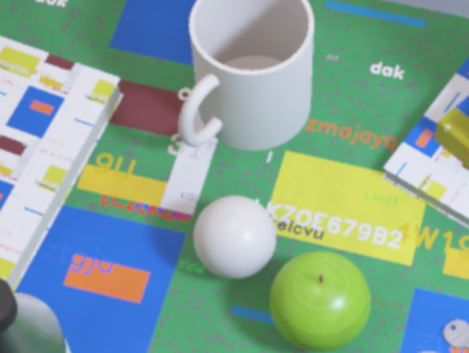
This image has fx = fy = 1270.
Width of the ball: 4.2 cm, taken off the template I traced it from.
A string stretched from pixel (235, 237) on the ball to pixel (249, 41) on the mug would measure 14.2 cm.
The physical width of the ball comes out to 4.2 cm.
